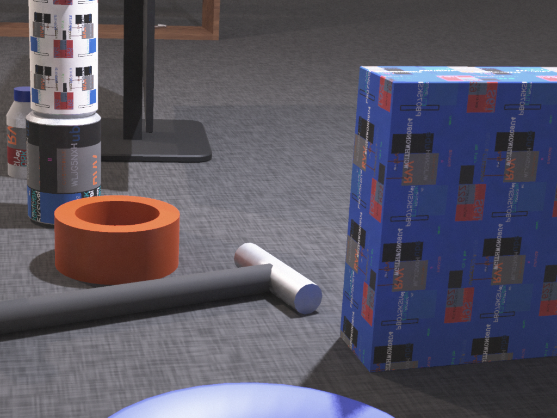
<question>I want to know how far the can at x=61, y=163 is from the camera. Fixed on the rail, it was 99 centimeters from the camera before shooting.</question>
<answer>99 centimeters</answer>
